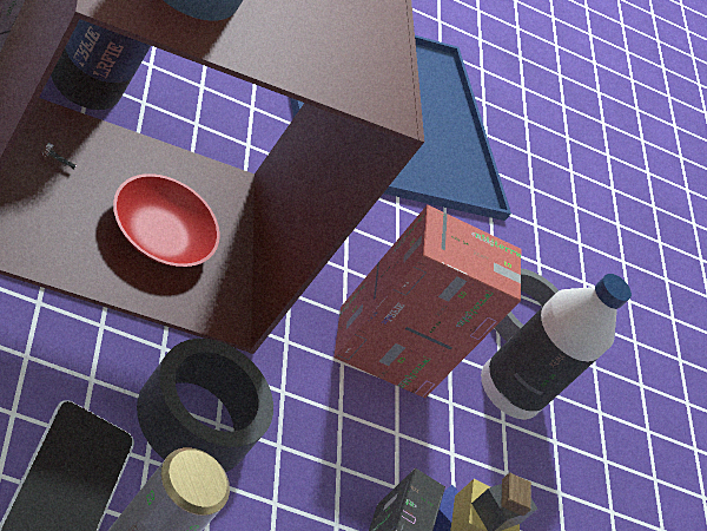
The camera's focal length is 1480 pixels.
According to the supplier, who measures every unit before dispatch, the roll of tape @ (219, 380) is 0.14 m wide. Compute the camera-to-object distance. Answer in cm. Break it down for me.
True span ≈ 14.0 cm, as given
Edge pixels: (158, 367), (251, 447)
Apparent span = √((251 - 158)² + (447 - 367)²) = 123 px
Depth = focal length · true span / apparent span = 1480 · 14.0 / 123 = 168.5 cm
